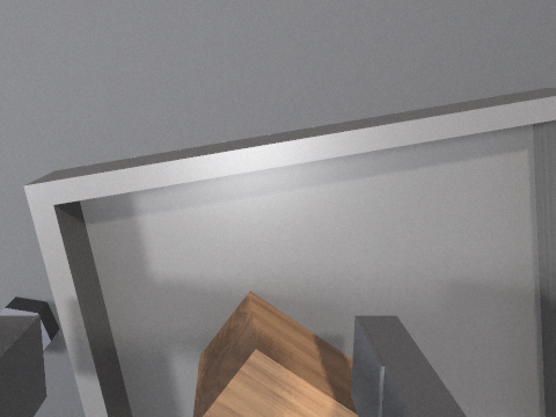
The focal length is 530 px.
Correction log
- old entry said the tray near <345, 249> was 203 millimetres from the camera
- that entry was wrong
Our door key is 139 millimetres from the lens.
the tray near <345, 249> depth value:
158 millimetres
